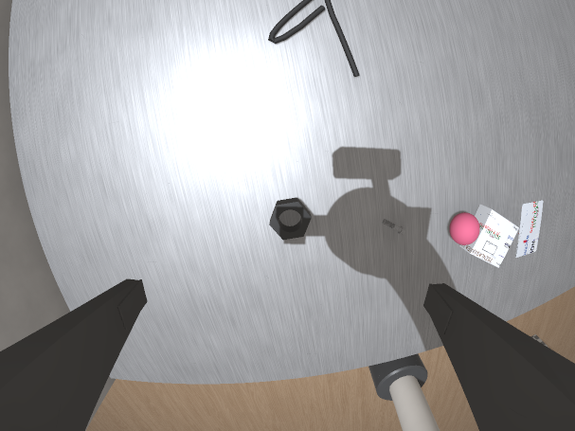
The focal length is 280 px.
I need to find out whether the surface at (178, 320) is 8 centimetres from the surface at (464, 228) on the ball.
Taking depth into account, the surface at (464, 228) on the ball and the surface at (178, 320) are 39 centimetres apart.
